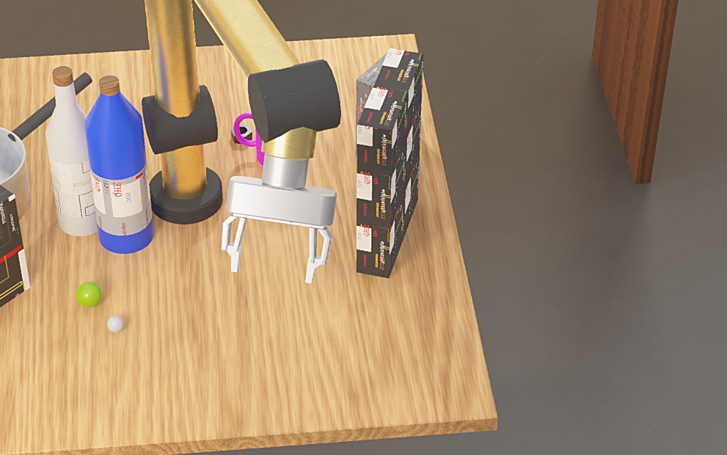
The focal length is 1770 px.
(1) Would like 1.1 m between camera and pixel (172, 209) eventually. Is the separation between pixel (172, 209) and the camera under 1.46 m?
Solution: No
